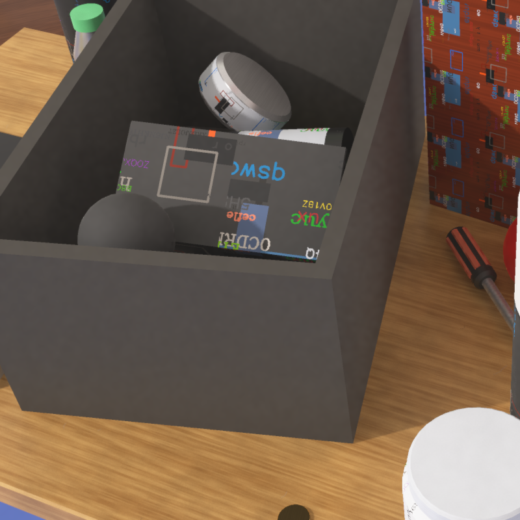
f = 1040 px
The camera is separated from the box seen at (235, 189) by 778 mm.
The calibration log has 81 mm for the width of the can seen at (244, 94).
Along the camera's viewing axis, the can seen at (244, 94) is 915 mm out.
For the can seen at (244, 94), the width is 81 mm.
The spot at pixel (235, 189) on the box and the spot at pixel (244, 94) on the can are 165 mm apart.
